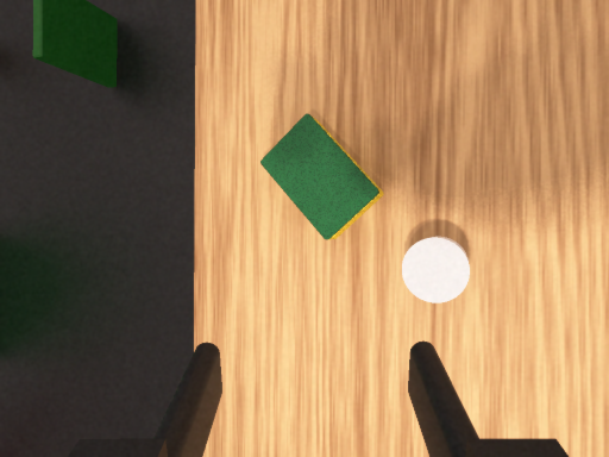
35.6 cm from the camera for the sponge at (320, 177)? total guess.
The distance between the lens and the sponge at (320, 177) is 44.6 cm.
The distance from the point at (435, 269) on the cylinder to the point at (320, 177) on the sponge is 14.4 cm.
